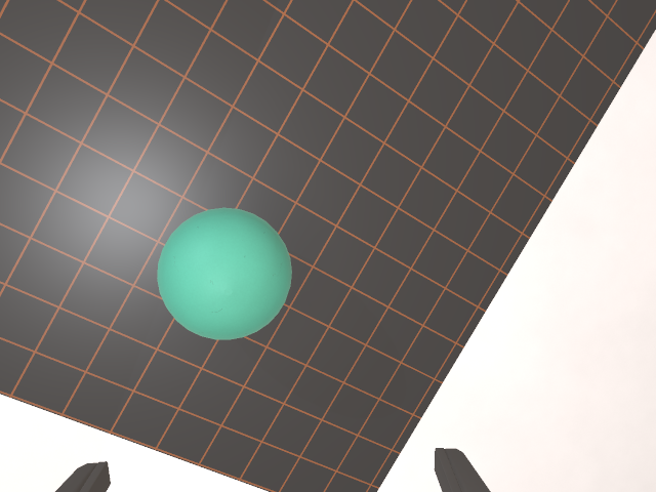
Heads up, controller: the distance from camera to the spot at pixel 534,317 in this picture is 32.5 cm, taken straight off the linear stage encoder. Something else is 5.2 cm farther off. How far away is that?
37.7 cm

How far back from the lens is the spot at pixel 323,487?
31.3 cm

